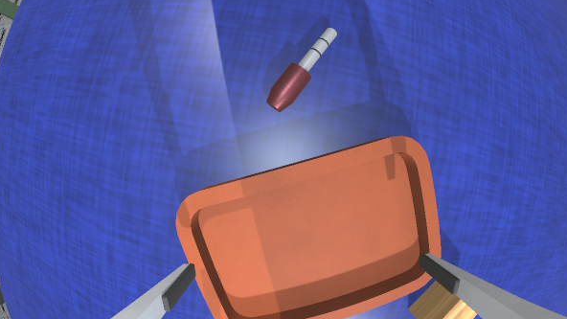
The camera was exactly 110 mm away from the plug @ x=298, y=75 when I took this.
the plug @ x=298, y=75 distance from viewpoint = 110 mm
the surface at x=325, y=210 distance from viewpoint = 122 mm
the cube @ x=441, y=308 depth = 107 mm
